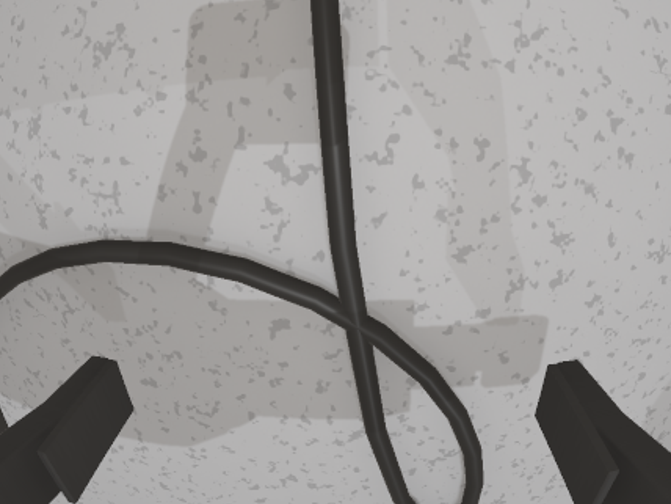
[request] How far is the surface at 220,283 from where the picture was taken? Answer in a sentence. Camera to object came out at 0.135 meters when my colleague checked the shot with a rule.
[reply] I'll go with the given 0.135 meters.
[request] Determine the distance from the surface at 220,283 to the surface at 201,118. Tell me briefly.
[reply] Straight line: 0.052 meters.
